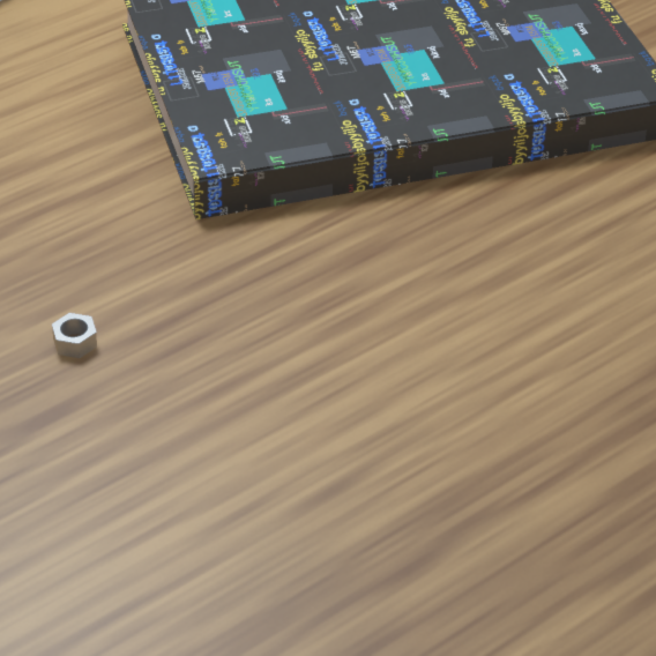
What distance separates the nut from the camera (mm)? About 625 millimetres
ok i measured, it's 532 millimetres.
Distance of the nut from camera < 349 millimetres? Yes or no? No
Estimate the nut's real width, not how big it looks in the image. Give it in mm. About 11 millimetres
